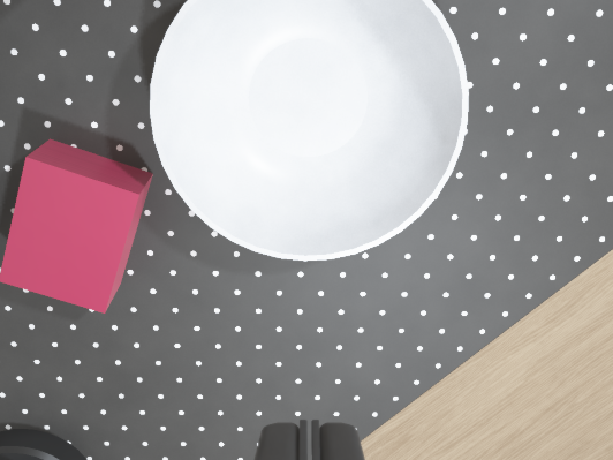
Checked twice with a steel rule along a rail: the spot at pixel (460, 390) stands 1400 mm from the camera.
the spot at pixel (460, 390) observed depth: 1400 mm
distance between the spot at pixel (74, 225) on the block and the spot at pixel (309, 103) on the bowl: 144 mm
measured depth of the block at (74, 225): 361 mm
